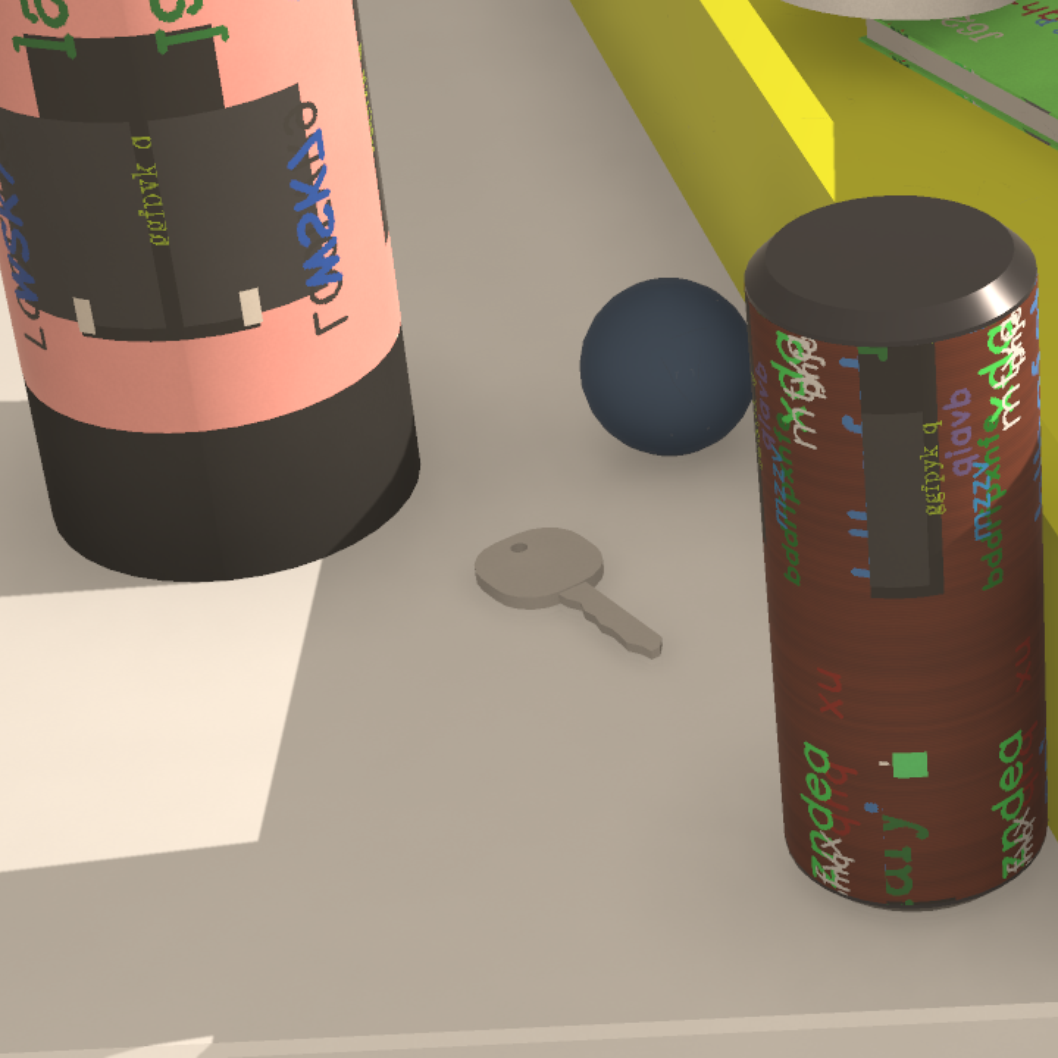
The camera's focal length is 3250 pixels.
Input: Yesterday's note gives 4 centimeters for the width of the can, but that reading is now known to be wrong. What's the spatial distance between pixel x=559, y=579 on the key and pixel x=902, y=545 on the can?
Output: 17 centimeters
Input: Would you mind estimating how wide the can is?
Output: 5.2 centimeters
